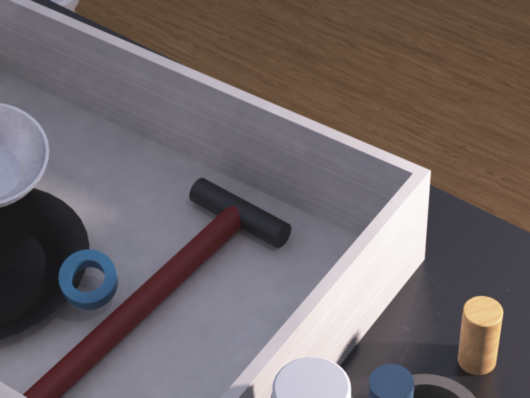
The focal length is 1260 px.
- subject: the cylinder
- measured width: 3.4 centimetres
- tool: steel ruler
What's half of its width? 1.7 centimetres.
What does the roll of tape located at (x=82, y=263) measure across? 5.3 centimetres.
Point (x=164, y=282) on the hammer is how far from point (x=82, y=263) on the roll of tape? 7.9 centimetres.
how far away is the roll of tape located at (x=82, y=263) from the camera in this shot 119 centimetres.
